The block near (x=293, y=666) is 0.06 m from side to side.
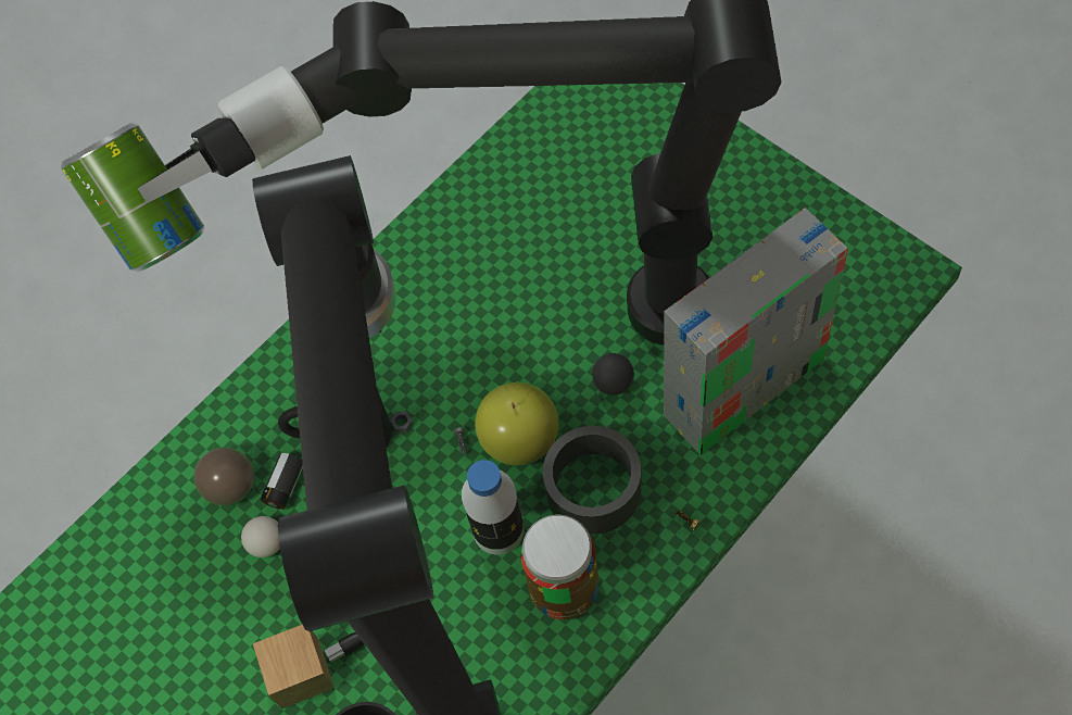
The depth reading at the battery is 1.54 m.
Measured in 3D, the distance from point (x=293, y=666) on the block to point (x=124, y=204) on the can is 0.46 m.
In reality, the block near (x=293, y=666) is 0.06 m wide.
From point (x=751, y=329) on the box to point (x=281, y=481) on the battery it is 0.52 m.
